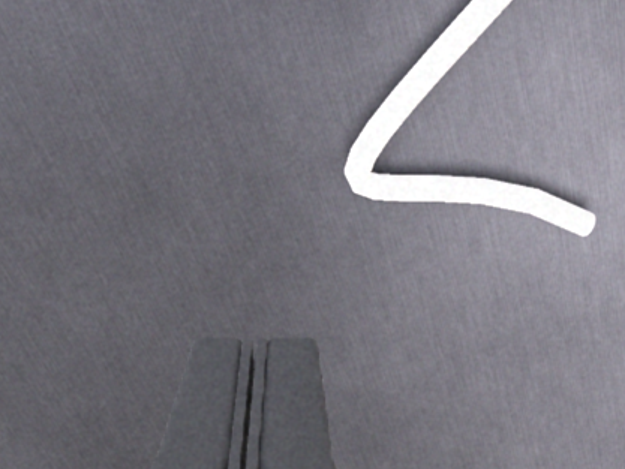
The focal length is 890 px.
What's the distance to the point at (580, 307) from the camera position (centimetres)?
24.1

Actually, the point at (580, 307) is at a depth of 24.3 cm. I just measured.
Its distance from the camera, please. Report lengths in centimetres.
24.3

